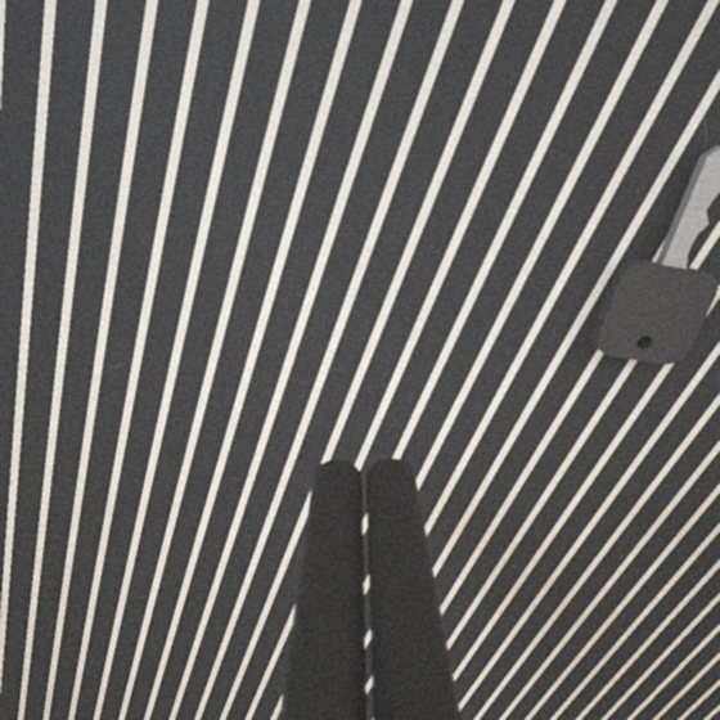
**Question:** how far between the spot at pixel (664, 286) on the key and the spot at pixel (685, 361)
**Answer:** 2.8 cm

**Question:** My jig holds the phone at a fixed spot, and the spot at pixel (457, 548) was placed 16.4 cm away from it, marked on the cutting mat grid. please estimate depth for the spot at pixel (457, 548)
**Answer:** 16.4 cm

